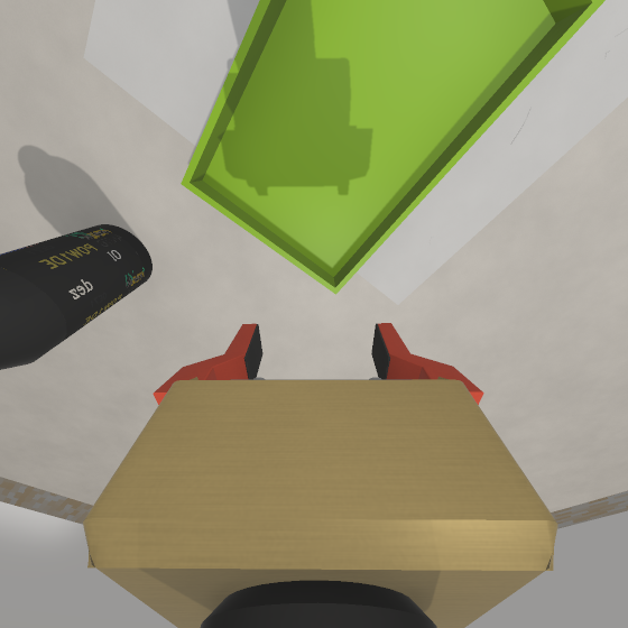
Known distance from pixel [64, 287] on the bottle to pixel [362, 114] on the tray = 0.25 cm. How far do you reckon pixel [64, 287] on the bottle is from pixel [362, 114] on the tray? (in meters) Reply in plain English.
I think there's been a mix-up: it looks like 0.25 m, not 0.25 cm.

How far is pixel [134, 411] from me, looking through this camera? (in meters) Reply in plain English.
Pixel [134, 411] sits about 0.388 m away.

